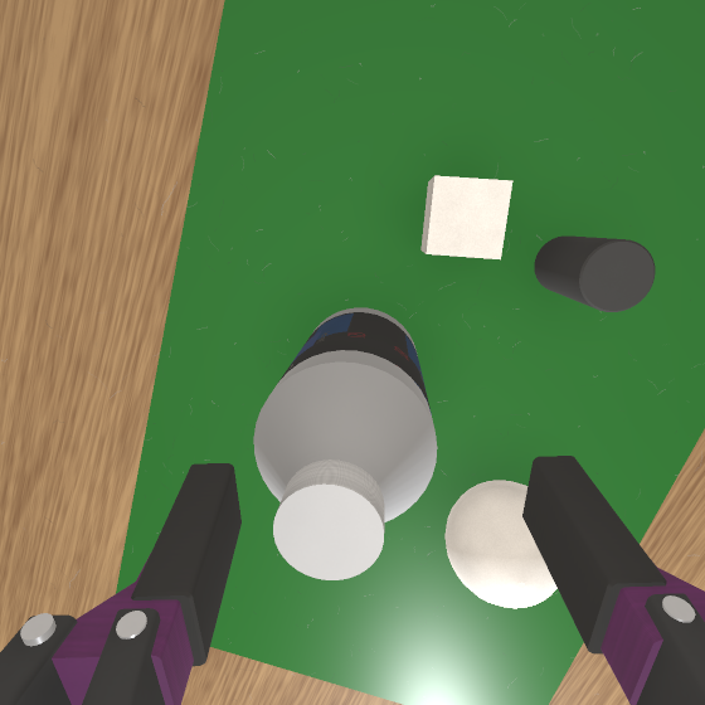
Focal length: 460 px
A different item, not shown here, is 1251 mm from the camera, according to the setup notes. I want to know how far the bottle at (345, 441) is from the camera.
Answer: About 141 mm
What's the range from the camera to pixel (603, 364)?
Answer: About 265 mm
